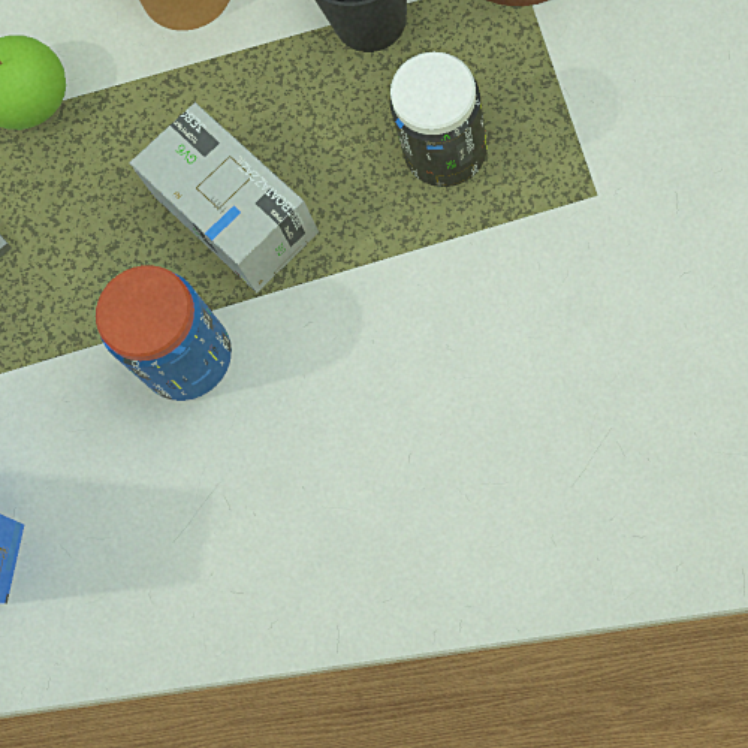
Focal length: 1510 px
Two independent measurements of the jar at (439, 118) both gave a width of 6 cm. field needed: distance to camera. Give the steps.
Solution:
Real size = 6.0 cm (from the question)
Edges: (397, 129), (481, 108)
Size in pixels = √((481 - 397)² + (129 - 108)²) = 87 px
Distance from the camera = focal length × real size / size in pixels = 1510 × 6.0 / 87 = 104.1 cm
